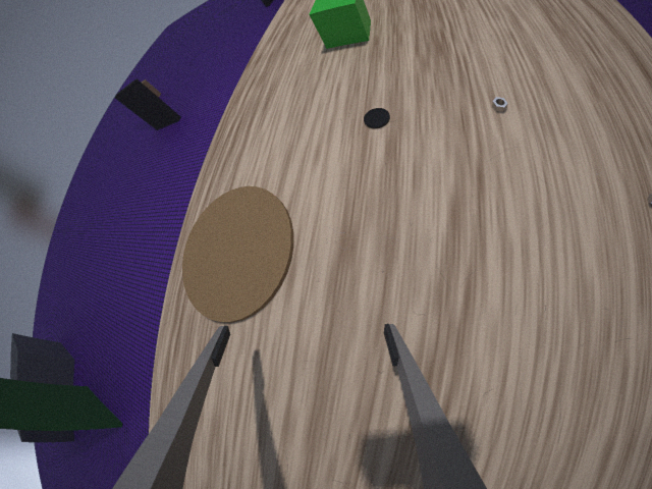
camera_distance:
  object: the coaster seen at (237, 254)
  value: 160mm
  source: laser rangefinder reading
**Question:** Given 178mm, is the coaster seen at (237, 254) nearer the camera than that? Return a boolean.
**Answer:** true

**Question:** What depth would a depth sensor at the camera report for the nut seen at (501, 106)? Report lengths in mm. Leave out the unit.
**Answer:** 126

